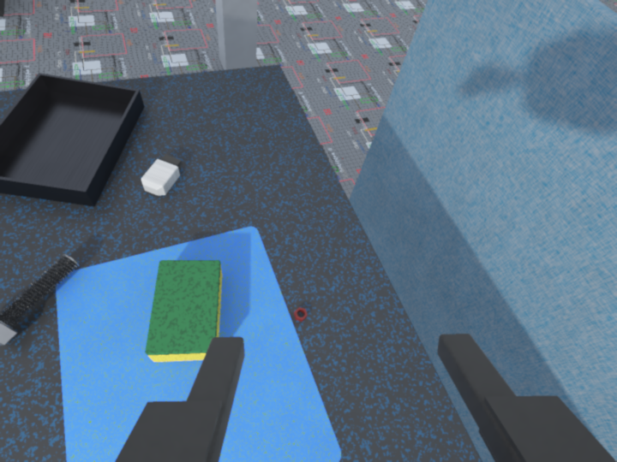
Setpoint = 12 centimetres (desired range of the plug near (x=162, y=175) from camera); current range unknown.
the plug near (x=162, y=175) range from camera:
45.1 centimetres
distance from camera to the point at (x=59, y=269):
36.7 centimetres
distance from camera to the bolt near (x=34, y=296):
35.2 centimetres
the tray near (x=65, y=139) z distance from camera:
48 centimetres
